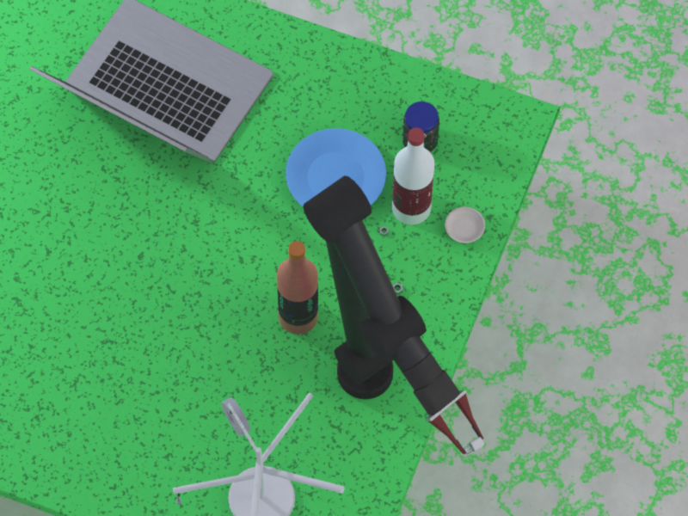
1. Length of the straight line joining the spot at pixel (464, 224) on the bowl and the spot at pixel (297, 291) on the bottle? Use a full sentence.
The distance from the spot at pixel (464, 224) on the bowl to the spot at pixel (297, 291) on the bottle is 0.44 m.
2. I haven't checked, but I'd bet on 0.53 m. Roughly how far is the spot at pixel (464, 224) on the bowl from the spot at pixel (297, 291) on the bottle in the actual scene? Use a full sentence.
The direct distance between the spot at pixel (464, 224) on the bowl and the spot at pixel (297, 291) on the bottle works out to 0.44 m.
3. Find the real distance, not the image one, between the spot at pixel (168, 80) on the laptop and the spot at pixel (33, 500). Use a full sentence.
In the real scene, the spot at pixel (168, 80) on the laptop and the spot at pixel (33, 500) are separated by 0.91 m, point to point.
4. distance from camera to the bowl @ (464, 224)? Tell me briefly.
Measured from the camera, the bowl @ (464, 224) is 5.17 m away.
